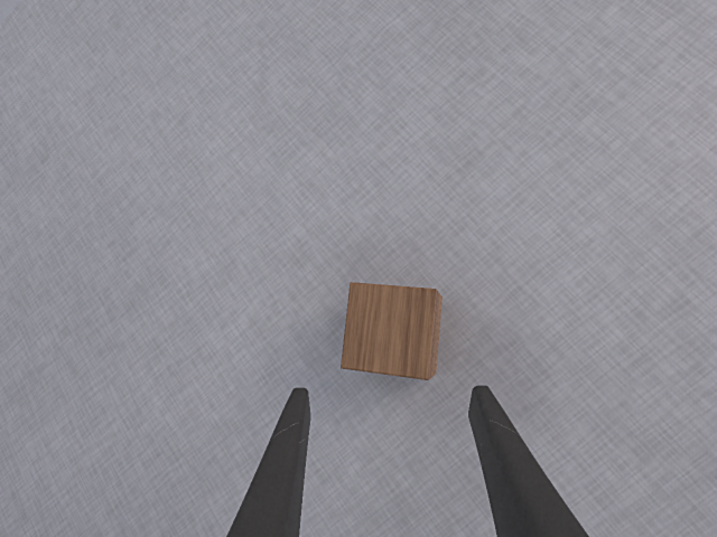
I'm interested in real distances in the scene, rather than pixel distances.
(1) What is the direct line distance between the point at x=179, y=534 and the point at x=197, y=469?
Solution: 39 millimeters
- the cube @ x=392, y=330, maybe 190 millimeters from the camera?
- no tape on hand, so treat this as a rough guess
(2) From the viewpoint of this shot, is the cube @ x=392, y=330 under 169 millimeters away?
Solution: No
